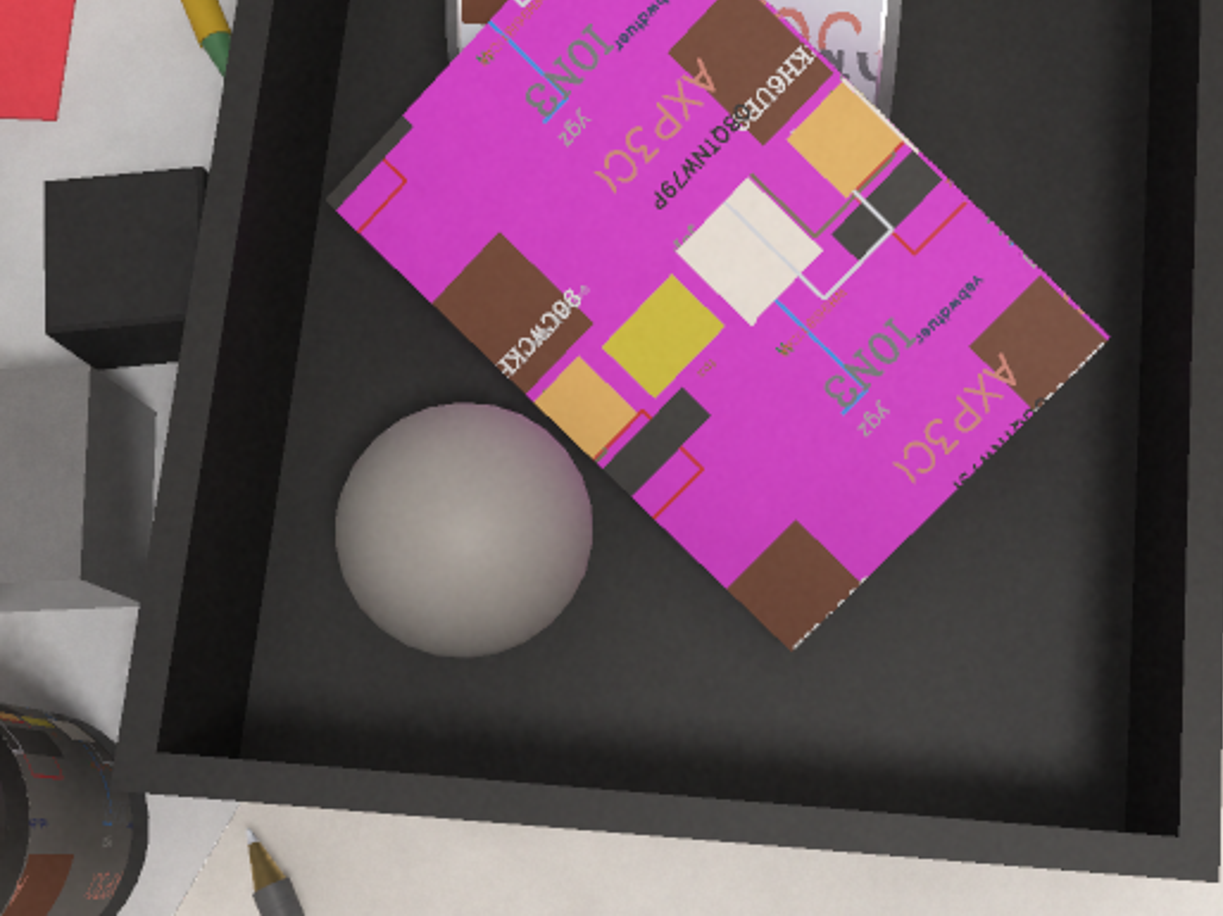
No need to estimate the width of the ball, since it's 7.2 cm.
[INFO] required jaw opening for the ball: 7.2 cm.
